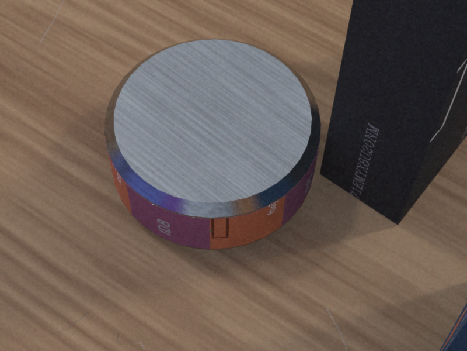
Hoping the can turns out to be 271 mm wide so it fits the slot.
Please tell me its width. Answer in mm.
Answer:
83
